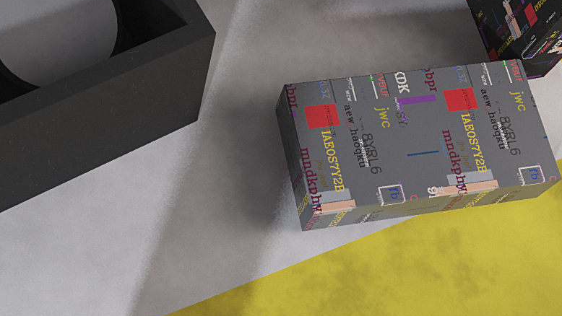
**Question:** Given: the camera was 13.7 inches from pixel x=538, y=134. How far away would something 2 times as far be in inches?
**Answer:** That would be 27.4 inches.

